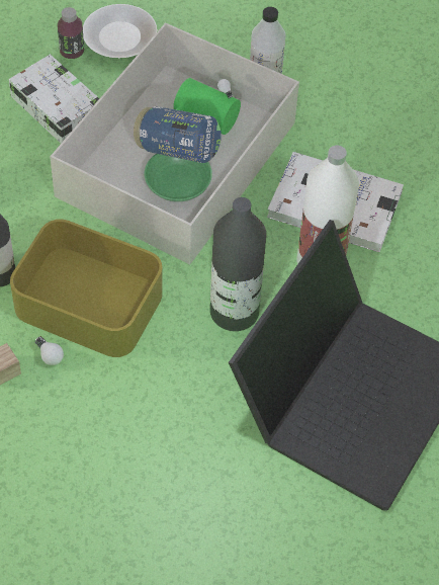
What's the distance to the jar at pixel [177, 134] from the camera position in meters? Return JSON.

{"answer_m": 2.52}

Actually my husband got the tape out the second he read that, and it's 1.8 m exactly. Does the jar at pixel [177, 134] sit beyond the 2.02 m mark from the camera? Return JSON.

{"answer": false}

